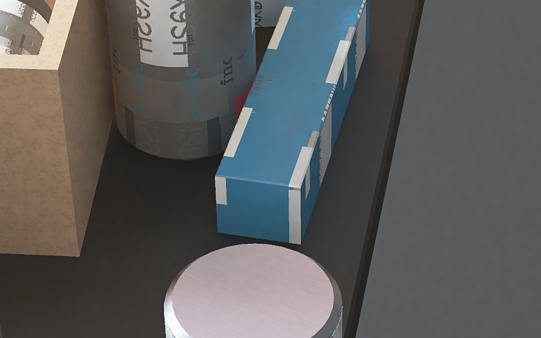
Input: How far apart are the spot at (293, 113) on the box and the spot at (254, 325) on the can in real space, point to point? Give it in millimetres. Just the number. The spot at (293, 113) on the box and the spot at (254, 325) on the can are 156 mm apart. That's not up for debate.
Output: 156
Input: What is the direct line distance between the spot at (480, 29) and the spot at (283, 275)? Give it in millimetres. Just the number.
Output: 1461
